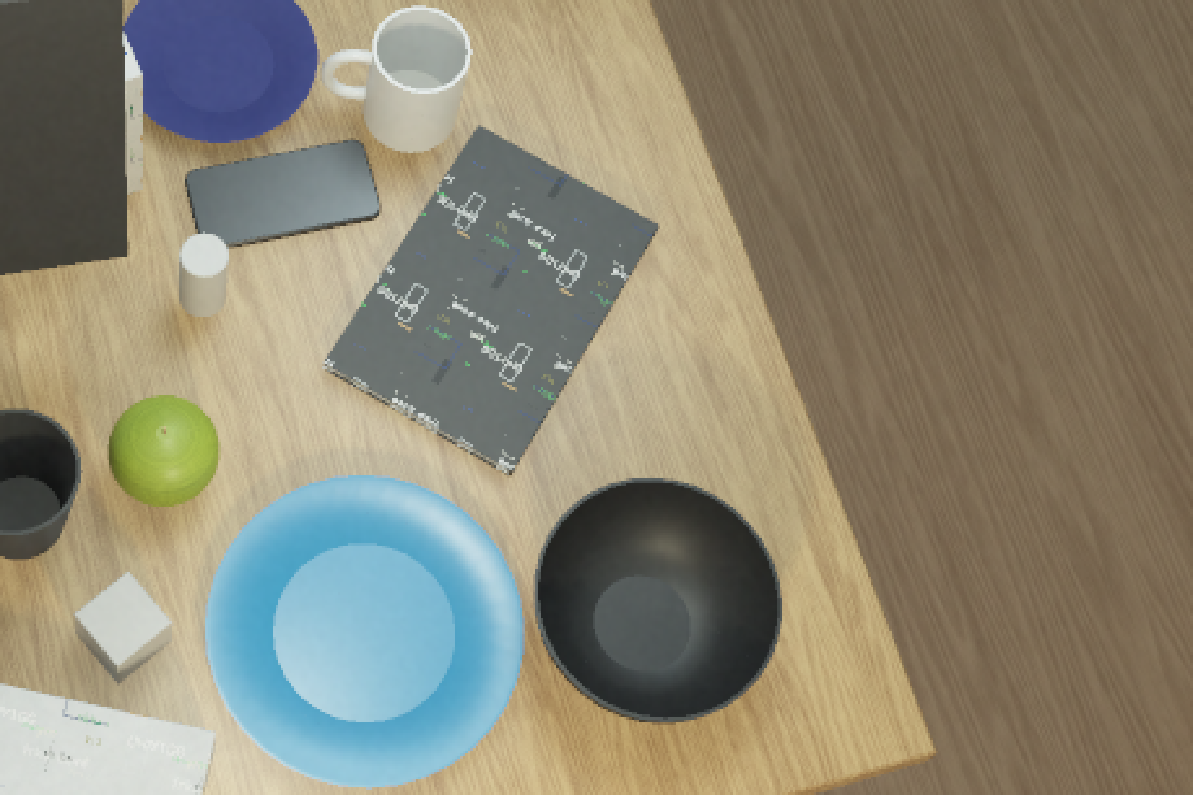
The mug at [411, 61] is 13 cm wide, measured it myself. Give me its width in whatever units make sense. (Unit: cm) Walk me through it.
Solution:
Actual size = 13.0 cm (from the question)
So the width is 13.0 cm.
